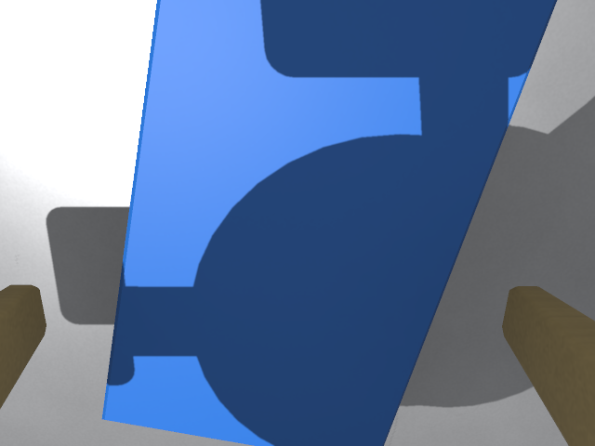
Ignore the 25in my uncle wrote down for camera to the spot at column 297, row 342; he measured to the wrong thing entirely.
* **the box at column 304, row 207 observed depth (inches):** 4.1
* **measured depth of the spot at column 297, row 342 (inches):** 4.5
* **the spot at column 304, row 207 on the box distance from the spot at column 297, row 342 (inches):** 1.2
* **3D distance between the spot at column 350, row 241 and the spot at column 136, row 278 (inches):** 1.7
